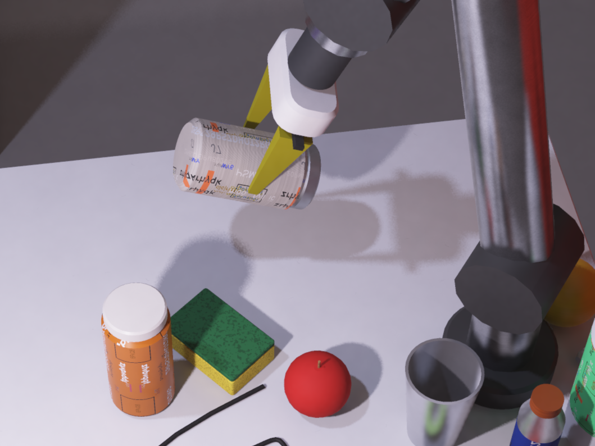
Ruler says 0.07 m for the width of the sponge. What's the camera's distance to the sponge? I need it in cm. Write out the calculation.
True size ≈ 7.0 cm (your figure)
Edge pixels: (197, 368), (241, 314)
Apparent size = √((241 - 197)² + (368 - 314)²) = 70 px
Focal length ≈ 1510 px
Distance from the camera = focal length × true size / apparent size = 1510 × 7.0 / 70 = 151.0 cm
